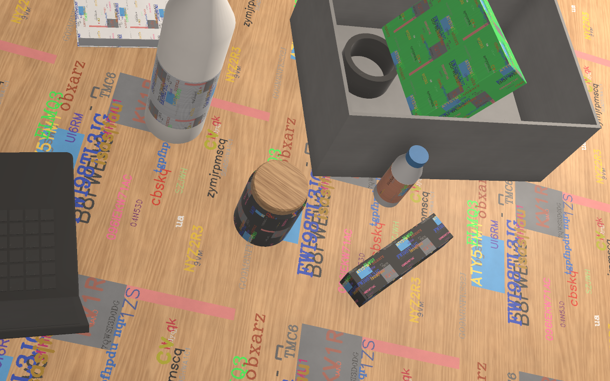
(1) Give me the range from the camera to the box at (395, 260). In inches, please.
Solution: About 44 in.
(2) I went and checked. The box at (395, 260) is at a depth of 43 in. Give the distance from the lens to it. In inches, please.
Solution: 43 in.
